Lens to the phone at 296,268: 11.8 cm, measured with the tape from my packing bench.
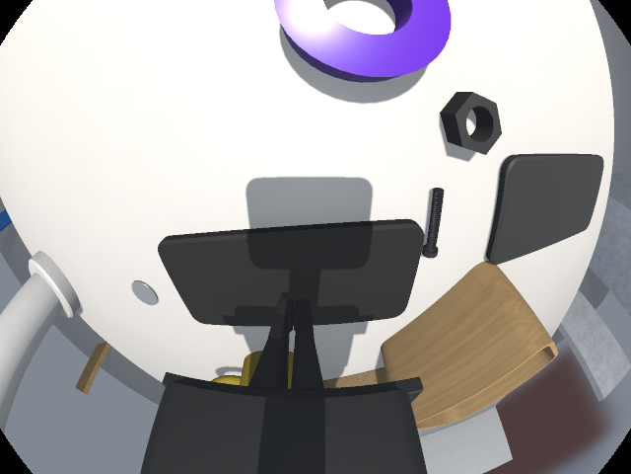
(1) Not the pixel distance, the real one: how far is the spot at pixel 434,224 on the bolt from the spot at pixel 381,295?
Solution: 5.2 cm
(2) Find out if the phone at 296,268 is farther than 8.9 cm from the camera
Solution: yes
